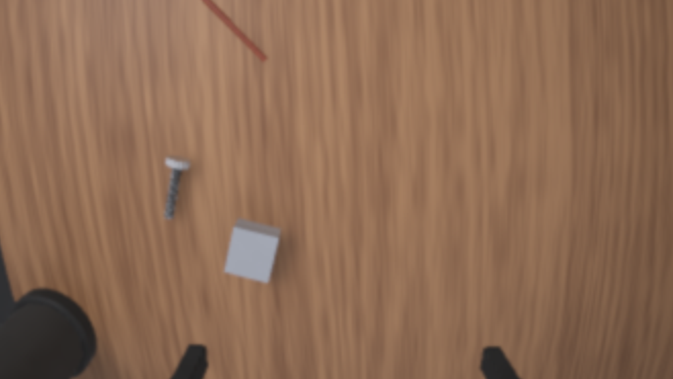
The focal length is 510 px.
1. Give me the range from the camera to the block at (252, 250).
0.377 m.
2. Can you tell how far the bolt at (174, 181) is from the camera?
0.372 m.
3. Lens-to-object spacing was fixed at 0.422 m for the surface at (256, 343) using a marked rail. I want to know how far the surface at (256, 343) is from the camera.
0.422 m.
